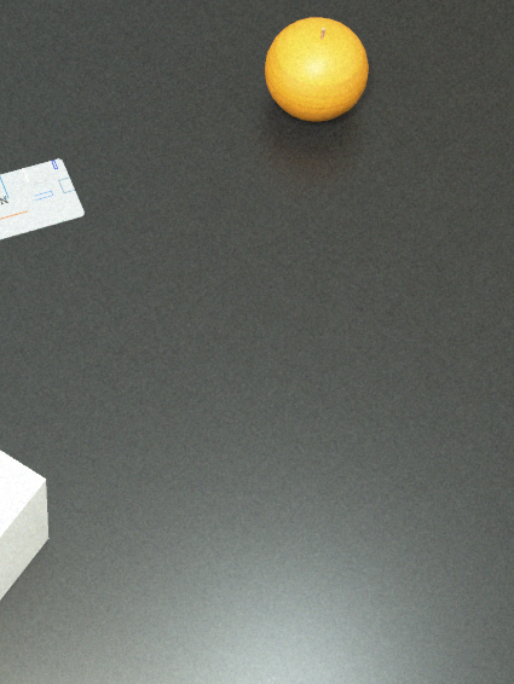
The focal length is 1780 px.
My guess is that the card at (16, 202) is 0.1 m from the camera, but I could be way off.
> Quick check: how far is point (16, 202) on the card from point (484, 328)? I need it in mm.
347
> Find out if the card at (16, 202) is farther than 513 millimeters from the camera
yep
